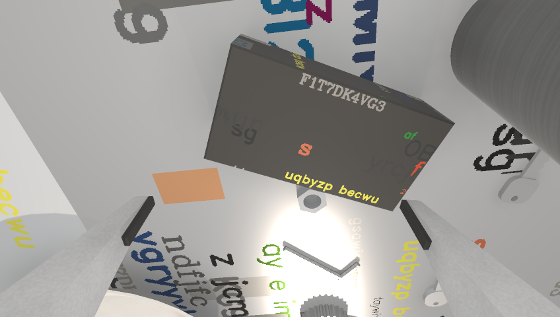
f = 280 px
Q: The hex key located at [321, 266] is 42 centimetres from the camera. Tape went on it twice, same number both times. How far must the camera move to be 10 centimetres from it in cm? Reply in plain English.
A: That would be 32 centimetres.
